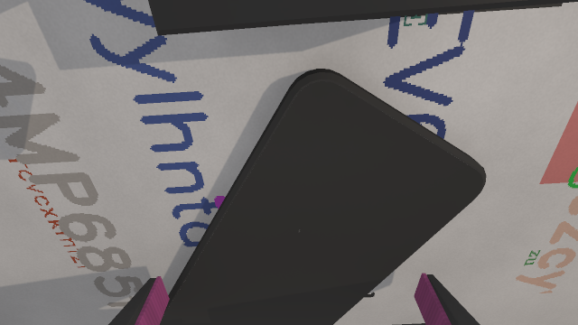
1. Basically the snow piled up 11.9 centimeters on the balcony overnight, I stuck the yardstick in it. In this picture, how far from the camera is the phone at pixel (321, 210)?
About 9.6 centimeters
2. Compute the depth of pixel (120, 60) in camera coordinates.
About 7.9 centimeters
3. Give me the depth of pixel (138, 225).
About 10.9 centimeters
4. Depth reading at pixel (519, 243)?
About 11.7 centimeters
